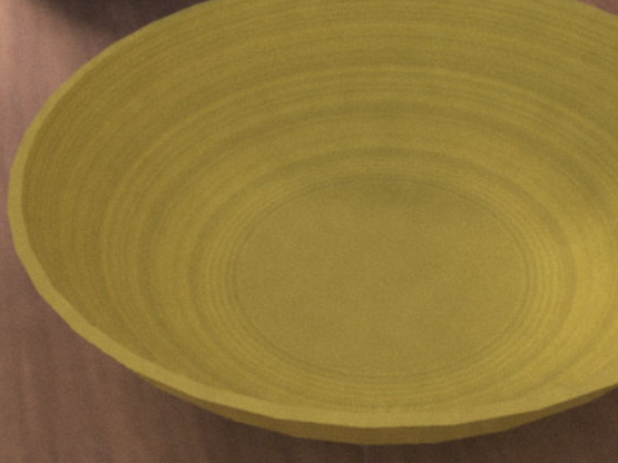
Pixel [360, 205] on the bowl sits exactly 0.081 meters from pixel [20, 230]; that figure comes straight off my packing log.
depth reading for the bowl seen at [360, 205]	0.219 meters
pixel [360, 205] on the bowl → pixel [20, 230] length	0.081 meters
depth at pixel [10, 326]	0.199 meters
